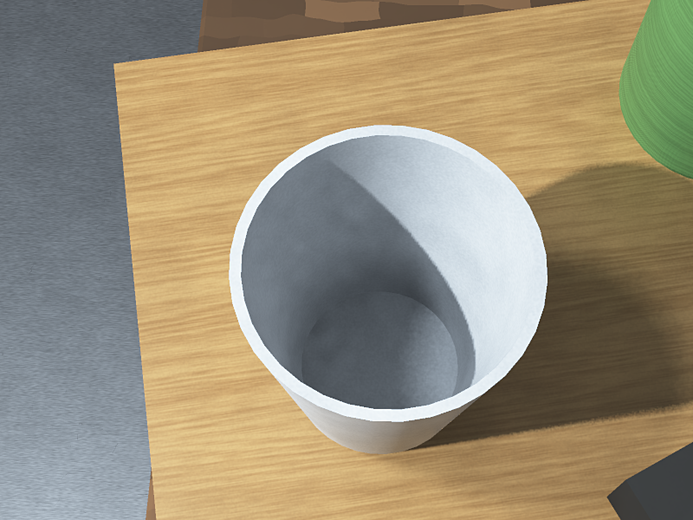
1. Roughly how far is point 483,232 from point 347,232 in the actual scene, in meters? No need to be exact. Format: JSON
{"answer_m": 0.04}
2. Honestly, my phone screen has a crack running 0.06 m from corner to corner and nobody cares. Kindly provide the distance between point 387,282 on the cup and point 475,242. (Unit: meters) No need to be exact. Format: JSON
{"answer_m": 0.05}
